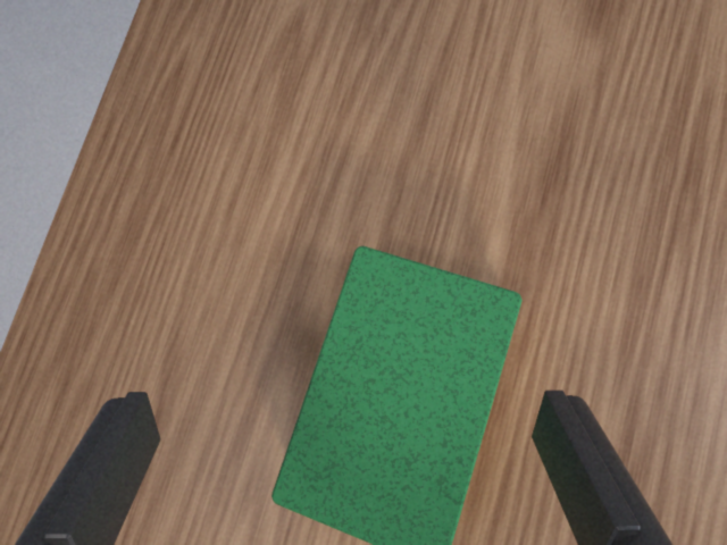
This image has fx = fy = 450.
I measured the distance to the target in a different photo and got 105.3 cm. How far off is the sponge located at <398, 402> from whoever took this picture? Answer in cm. 17.2 cm.
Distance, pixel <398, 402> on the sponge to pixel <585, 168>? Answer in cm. 13.9 cm.
